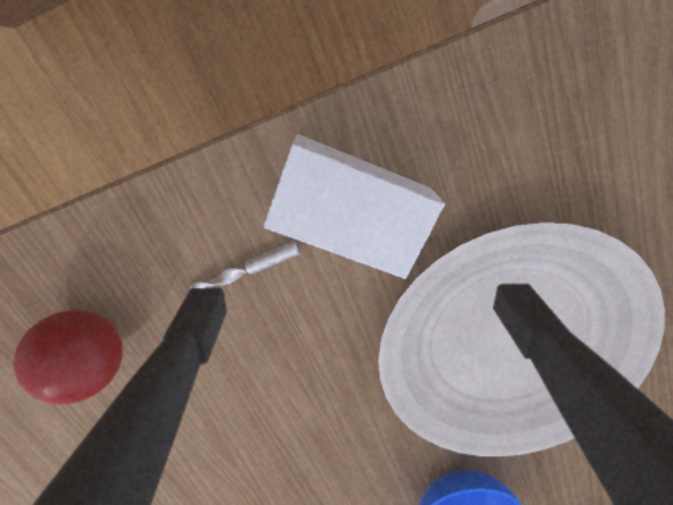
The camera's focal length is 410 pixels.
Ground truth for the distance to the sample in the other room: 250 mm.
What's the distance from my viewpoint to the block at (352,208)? 215 mm.
